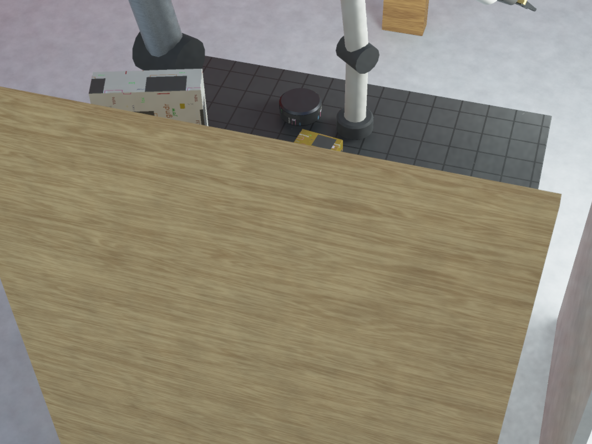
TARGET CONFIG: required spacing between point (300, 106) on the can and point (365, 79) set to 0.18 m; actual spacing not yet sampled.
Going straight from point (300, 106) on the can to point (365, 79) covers 0.16 m.
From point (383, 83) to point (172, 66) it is 1.39 m.
